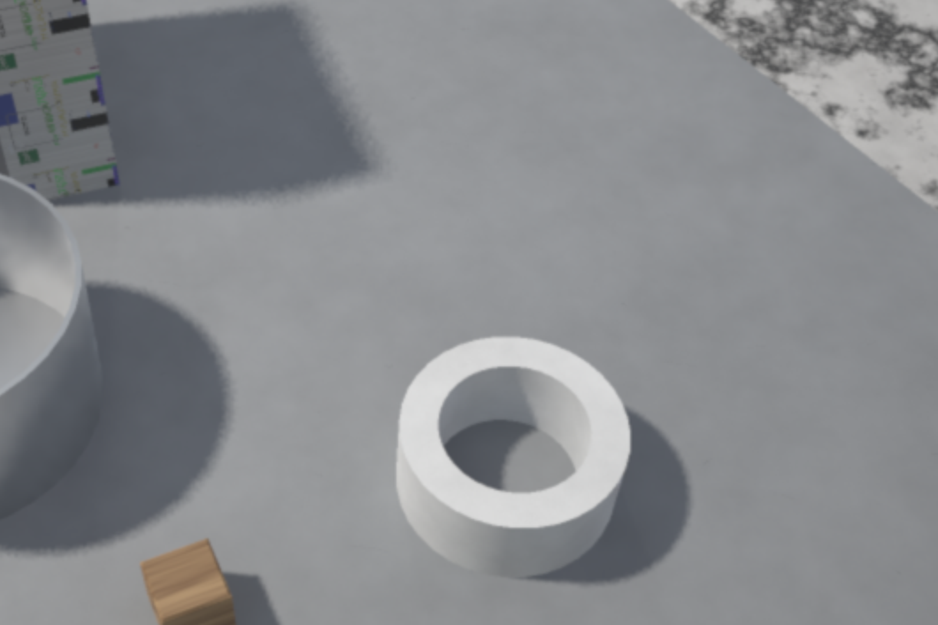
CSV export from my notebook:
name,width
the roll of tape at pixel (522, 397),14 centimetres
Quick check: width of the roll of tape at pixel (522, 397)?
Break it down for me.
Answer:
Real size ≈ 14.0 cm (from the question)
There's nothing to calculate: the width is 14.0 cm.
